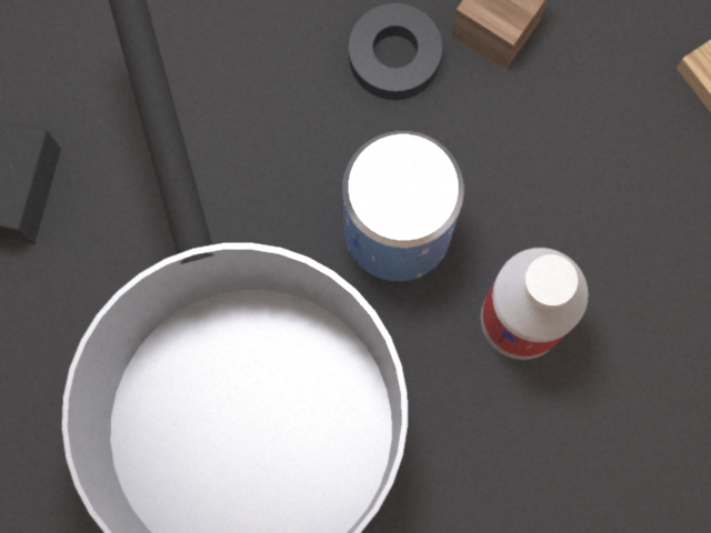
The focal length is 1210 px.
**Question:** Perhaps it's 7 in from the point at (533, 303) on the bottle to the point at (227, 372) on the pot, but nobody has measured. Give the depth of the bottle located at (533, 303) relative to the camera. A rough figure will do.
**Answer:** 28 in

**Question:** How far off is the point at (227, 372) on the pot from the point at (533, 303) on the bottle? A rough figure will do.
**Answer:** 9 in

